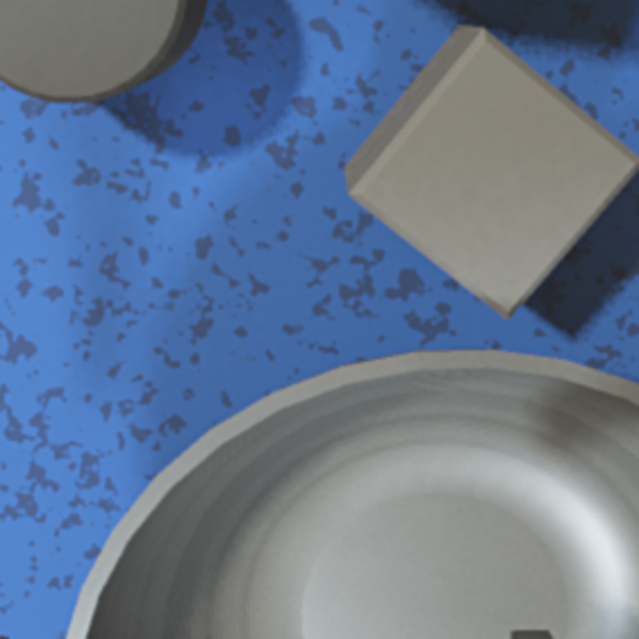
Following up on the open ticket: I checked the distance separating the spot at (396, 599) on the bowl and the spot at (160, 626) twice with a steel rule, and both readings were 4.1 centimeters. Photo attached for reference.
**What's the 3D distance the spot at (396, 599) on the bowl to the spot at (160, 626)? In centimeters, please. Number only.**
4.1

